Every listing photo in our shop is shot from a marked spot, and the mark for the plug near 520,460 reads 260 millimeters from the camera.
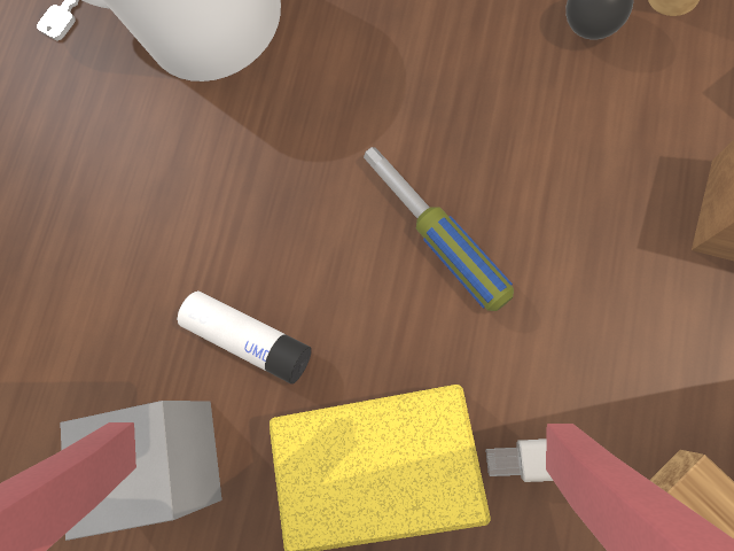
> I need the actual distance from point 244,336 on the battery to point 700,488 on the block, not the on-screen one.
approximately 223 millimeters
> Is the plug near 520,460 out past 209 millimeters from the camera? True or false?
true
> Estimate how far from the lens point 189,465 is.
approximately 265 millimeters
